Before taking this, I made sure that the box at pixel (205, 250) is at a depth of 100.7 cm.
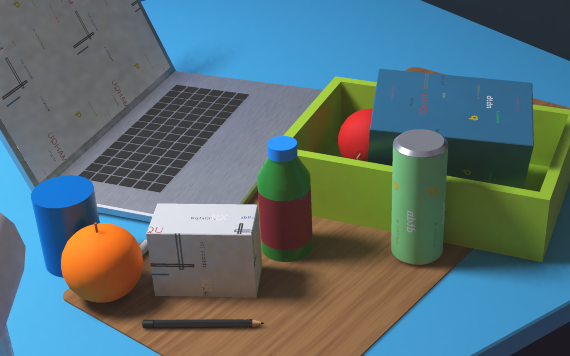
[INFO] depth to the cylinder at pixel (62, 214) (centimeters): 104.2
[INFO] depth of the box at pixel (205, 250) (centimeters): 100.7
